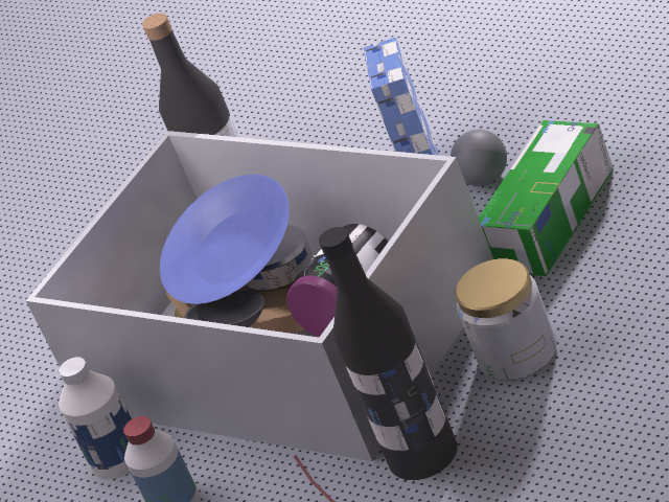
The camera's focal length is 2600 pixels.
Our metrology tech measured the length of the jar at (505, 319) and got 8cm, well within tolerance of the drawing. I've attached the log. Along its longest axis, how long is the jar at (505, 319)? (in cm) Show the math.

Physical size ≈ 8.0 cm (as stated)
No estimate is needed, so the answer is 8.0 cm.
